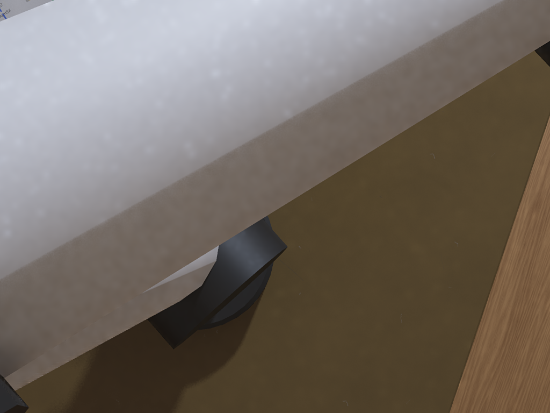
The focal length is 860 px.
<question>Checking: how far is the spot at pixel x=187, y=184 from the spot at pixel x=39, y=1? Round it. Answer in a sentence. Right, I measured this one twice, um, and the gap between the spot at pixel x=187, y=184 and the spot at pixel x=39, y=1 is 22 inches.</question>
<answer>A straight line from the spot at pixel x=187, y=184 to the spot at pixel x=39, y=1 would be 22 inches long.</answer>
